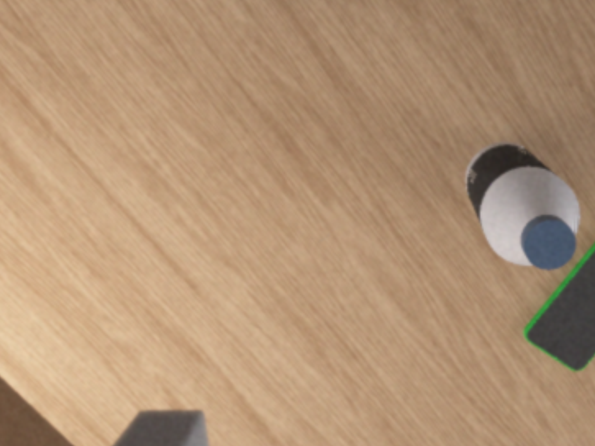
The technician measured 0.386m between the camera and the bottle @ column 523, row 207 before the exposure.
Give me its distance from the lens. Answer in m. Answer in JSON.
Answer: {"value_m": 0.386}
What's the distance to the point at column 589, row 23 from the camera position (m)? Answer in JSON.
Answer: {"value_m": 0.494}
